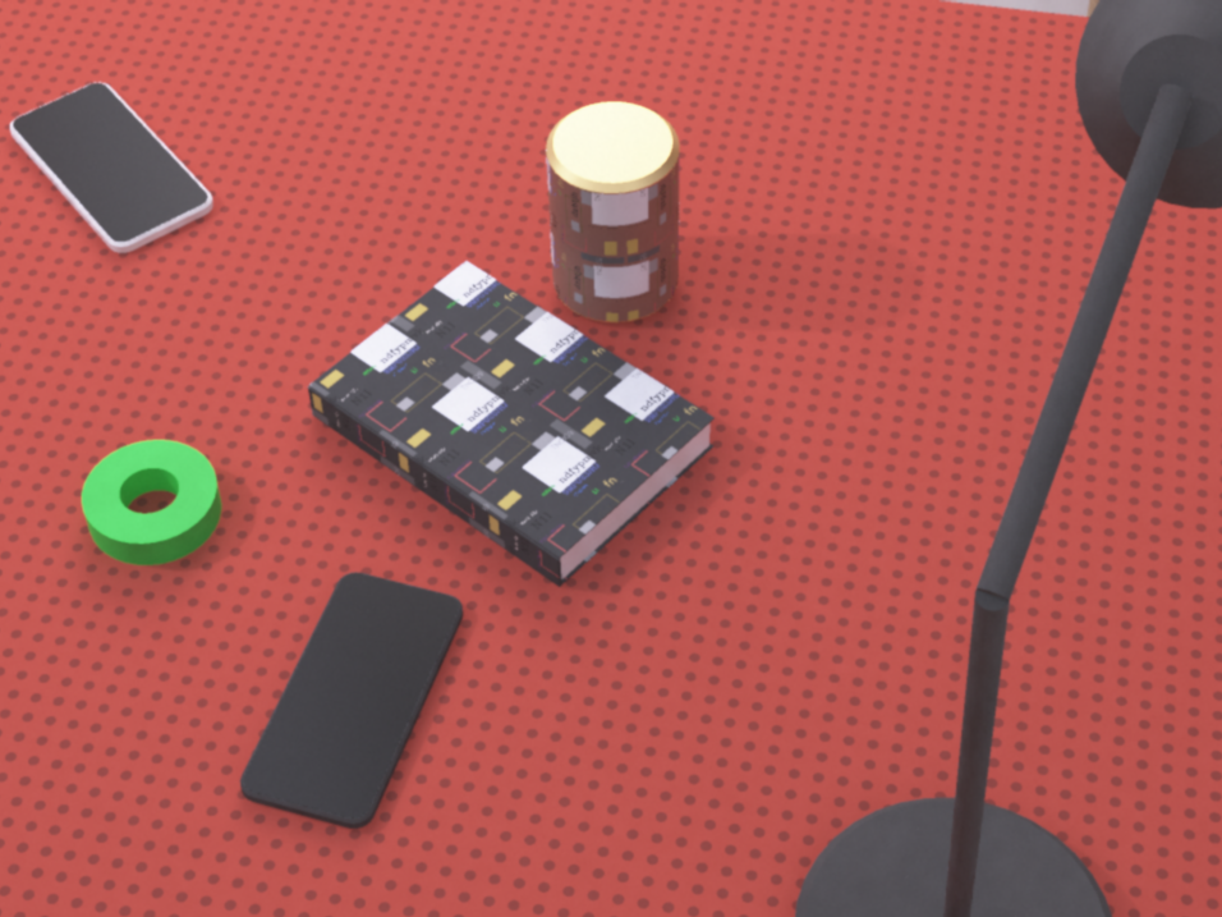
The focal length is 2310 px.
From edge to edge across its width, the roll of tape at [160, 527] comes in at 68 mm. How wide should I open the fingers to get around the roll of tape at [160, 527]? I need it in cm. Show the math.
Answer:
Actual span = 6.8 cm (given)
So the width is 6.8 cm.
